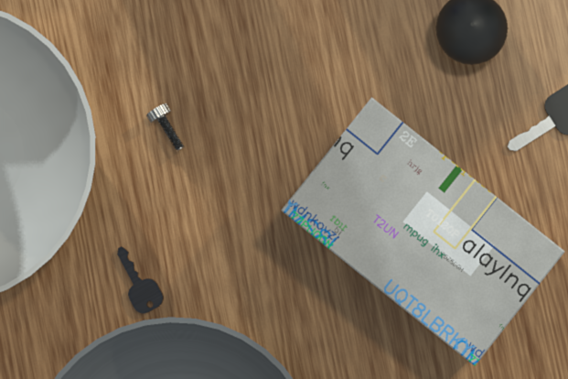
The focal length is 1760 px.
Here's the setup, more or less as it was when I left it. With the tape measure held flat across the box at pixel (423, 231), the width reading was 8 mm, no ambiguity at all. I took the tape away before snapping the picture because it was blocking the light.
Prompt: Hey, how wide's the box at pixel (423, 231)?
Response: 8 mm can't be right. It looks like about 8 cm.

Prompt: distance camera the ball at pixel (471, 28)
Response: 102.5 cm

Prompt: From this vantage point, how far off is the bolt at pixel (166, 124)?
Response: 105.3 cm

